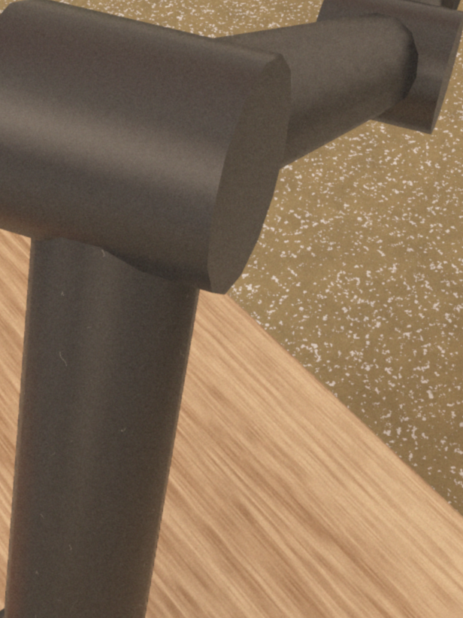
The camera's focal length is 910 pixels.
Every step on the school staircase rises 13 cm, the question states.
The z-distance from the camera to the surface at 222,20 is 185 cm.
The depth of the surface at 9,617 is 27 cm.
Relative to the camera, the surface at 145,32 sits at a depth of 20 cm.
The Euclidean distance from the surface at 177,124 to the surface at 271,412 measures 32 cm.
